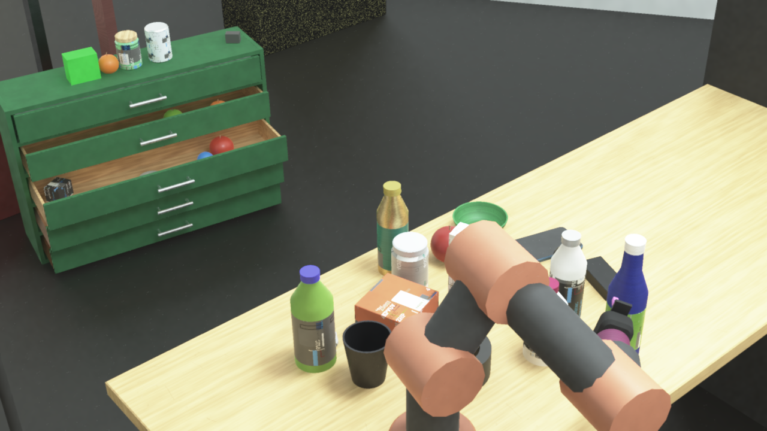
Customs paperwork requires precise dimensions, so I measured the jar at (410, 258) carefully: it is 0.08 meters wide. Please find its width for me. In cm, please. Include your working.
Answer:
Physical size ≈ 8.0 cm (your figure)
No estimate is needed, so the answer is 8.0 cm.
